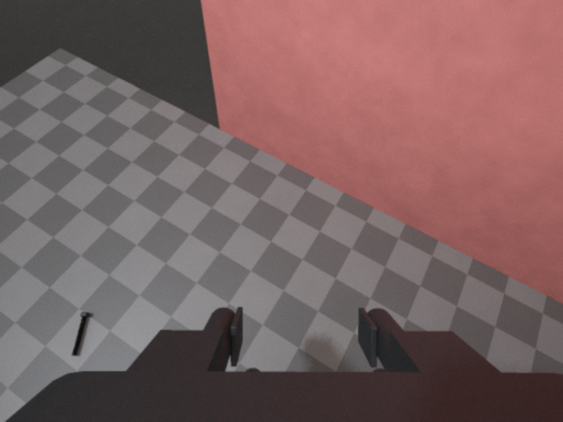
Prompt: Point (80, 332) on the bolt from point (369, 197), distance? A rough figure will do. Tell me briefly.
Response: 64 cm or so.

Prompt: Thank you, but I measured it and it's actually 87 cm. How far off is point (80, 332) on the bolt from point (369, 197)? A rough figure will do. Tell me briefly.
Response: 87 cm, going by the figure you gave.

